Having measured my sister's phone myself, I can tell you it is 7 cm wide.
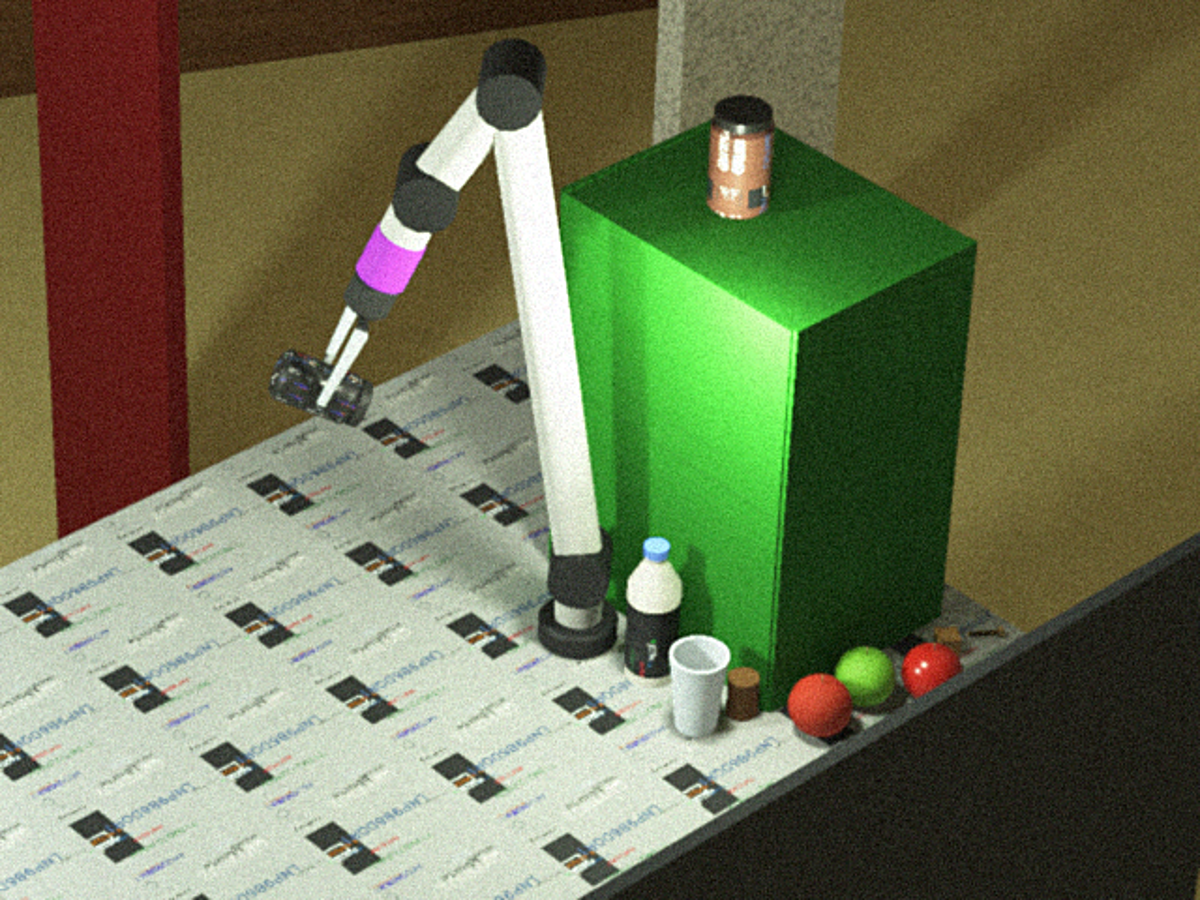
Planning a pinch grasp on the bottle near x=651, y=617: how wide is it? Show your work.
Distance ~ 535.0 cm
Opposite edges: (626, 611), (678, 614)
Span in pixels = sqrt((678 - 626)**2 + (614 - 611)**2) = 52 px
Focal length ~ 4400 px
True span = distance * span in pixels / focal length = 535.0 * 52 / 4400 = 6.3 cm
